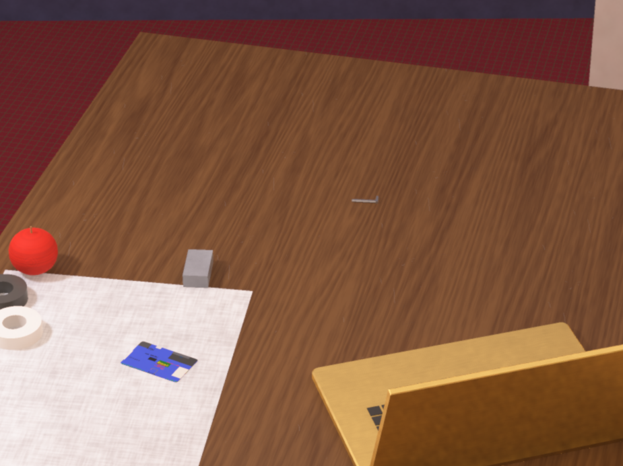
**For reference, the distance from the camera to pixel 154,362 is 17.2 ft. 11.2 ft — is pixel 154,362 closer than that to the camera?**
no

